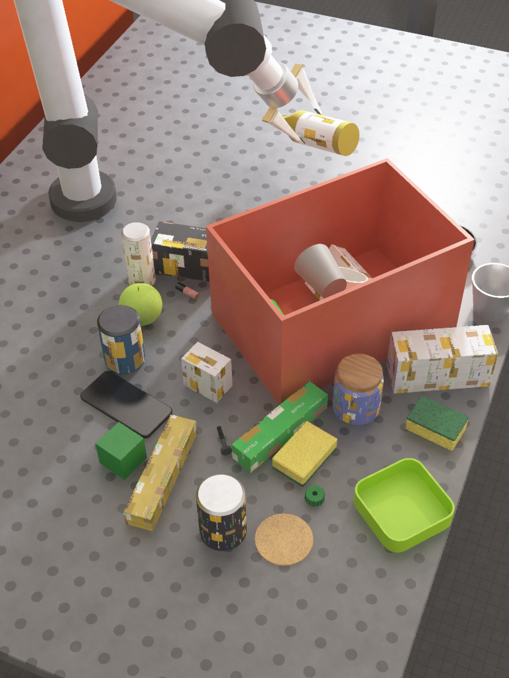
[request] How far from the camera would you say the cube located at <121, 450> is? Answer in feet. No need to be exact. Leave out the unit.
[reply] 5
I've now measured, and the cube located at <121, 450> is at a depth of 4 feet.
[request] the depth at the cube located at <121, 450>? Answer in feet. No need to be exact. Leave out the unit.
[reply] 4
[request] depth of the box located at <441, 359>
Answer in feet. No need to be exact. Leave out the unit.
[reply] 4
